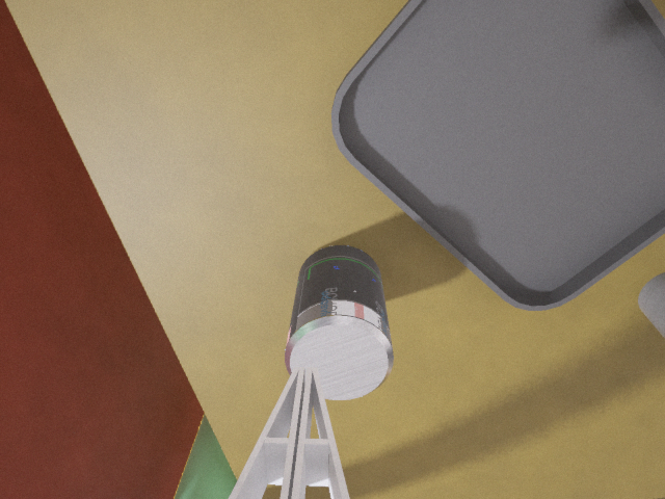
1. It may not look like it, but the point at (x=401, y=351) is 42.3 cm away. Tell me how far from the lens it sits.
It's 42.3 cm, as stated.
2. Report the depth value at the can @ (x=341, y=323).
27.4 cm.
